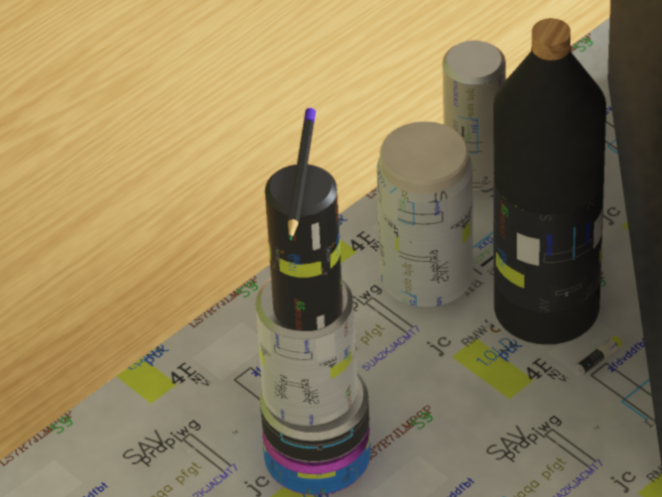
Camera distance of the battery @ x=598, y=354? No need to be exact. 2.7 m
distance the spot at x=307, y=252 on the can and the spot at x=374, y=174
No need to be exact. 1.6 m
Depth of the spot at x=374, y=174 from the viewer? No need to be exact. 4.1 m
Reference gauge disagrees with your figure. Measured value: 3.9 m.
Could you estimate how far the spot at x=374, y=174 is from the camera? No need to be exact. 3.9 m
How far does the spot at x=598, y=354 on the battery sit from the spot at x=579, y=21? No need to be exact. 1.5 m
